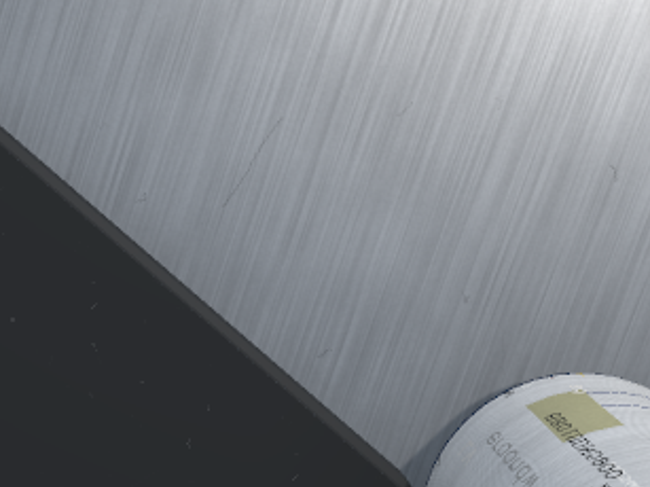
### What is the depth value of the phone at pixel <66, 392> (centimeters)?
24cm.

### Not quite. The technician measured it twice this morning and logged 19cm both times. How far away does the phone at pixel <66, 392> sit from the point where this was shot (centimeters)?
19cm.

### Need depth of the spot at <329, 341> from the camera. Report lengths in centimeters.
20.3cm.

